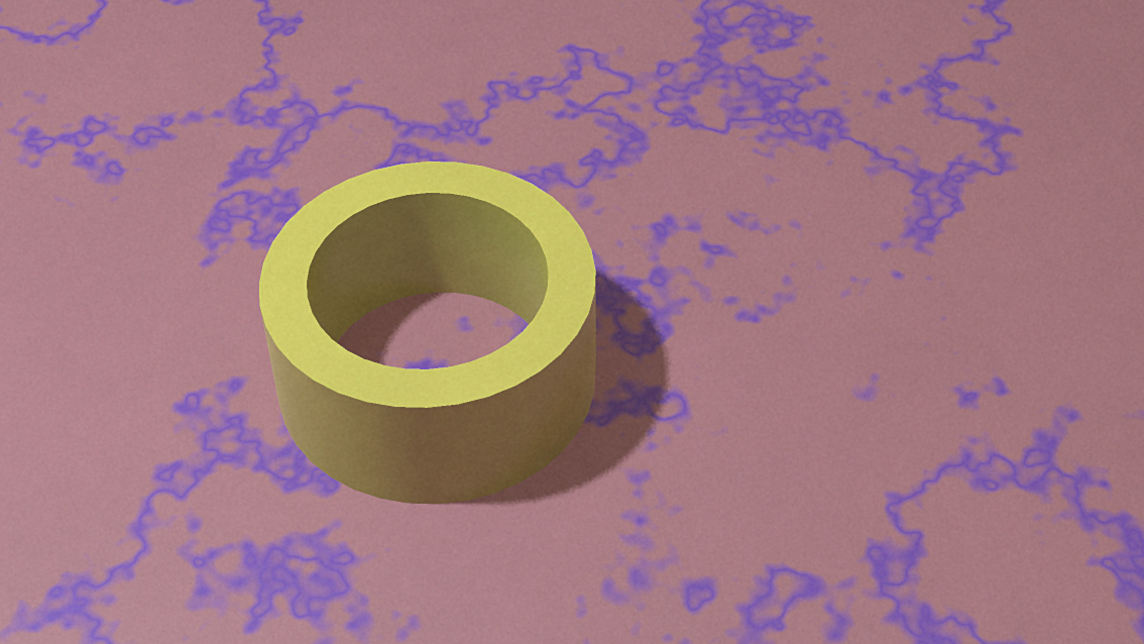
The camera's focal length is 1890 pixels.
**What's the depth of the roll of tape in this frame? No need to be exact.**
64 centimetres from the camera.

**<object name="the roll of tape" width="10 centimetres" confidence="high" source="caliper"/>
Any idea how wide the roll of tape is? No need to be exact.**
10 centimetres wide.

